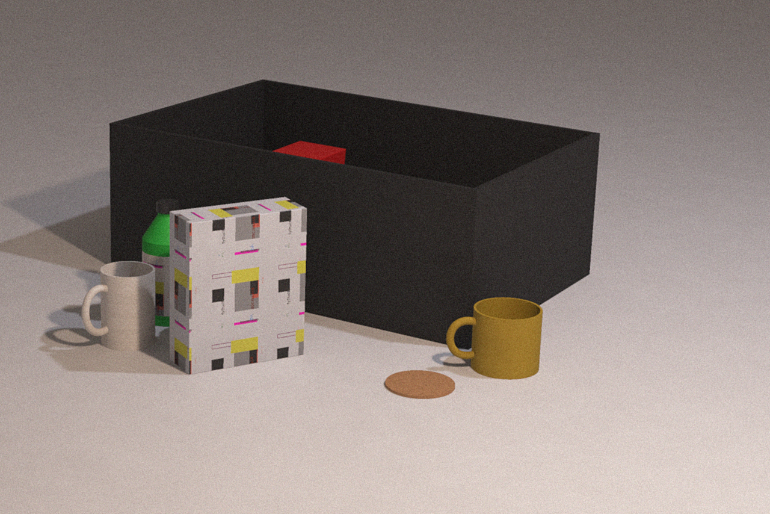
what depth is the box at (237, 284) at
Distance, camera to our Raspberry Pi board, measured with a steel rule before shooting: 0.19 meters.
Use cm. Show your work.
Actual span ≈ 17.4 cm
Endpoints: (169, 285), (304, 285)
Apparent span = 304 − 169 = 135 px
Focal length ≈ 1760 px
Depth = focal length × actual span ÷ apparent span = 1760 × 17.4 ÷ 135 = 226.8 cm
